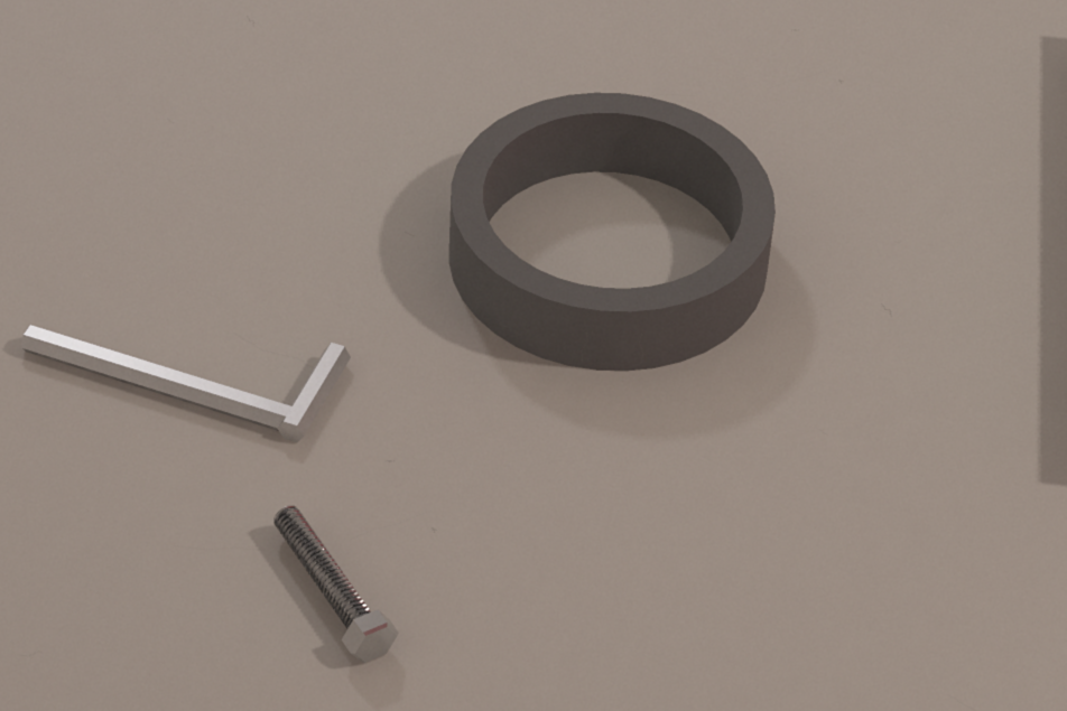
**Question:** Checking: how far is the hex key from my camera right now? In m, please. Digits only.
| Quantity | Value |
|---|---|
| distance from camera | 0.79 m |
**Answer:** 0.79

